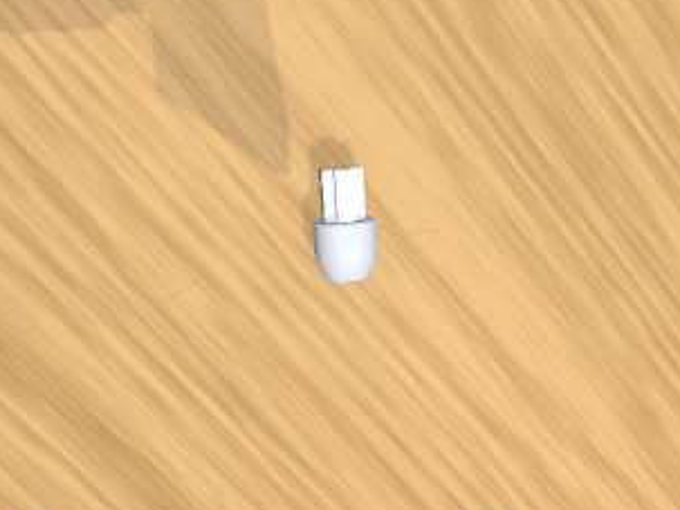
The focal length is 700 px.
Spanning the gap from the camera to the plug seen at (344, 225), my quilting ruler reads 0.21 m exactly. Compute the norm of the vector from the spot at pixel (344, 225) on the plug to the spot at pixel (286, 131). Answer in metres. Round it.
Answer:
I get 0.03 m.
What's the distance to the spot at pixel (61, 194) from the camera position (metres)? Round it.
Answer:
That's 0.21 m.
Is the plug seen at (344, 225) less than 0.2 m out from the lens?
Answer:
No
